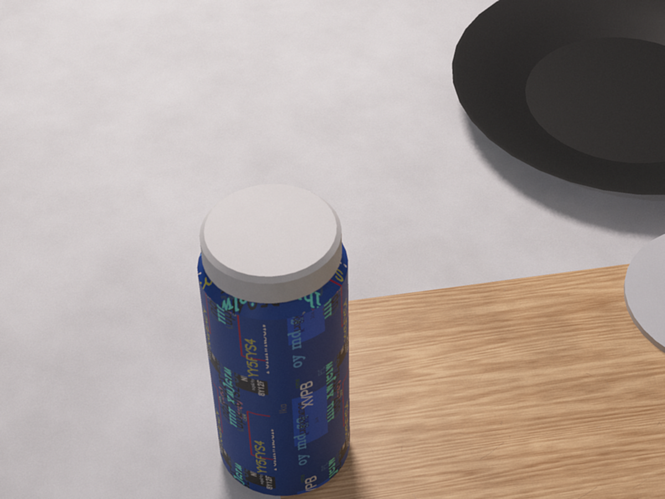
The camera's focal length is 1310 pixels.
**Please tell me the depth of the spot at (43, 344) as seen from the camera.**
approx. 67.4cm

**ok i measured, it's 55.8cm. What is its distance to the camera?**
55.8cm

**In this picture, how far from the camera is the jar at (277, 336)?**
approx. 43.1cm

